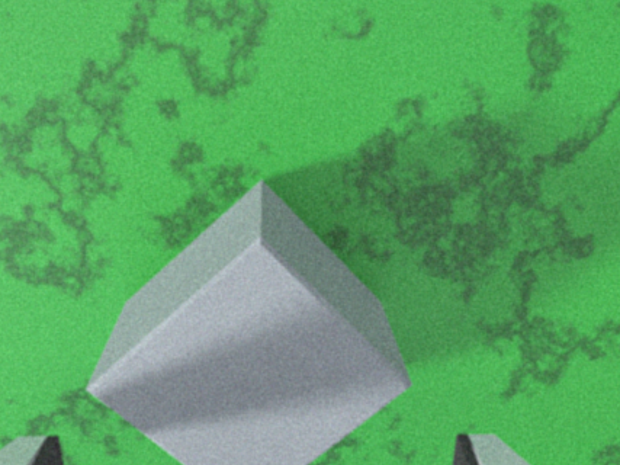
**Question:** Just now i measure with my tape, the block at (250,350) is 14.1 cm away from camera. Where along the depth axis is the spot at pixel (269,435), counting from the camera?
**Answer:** 15 cm.

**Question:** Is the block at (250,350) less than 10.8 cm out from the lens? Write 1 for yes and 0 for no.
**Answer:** 0

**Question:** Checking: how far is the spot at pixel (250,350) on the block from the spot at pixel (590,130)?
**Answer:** 11.7 cm.

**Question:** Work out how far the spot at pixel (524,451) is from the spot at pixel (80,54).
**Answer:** 19.5 cm.

